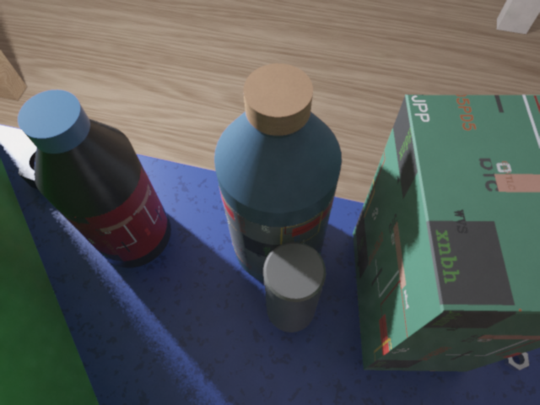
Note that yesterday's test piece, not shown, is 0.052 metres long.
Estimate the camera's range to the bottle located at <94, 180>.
0.236 metres
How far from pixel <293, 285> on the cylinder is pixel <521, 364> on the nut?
0.174 metres
